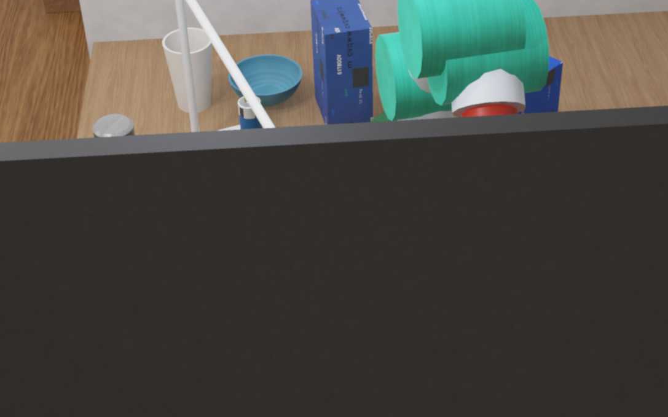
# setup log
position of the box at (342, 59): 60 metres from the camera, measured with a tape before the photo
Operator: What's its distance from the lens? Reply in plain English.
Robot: About 1.754 metres, going by the photo. Is 60 metres a typo?
